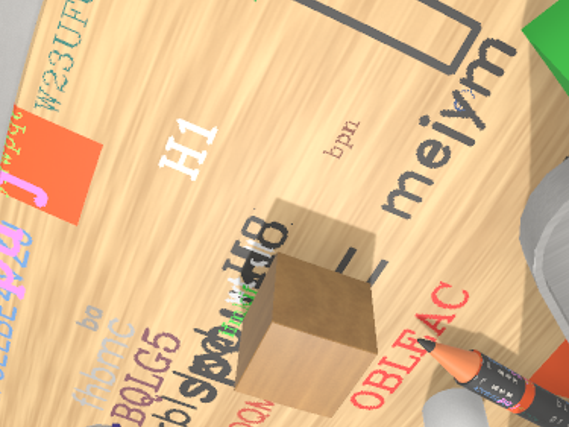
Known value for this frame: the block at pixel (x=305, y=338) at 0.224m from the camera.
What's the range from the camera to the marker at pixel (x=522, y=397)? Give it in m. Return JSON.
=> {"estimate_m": 0.277}
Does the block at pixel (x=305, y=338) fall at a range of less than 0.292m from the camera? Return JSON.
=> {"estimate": true}
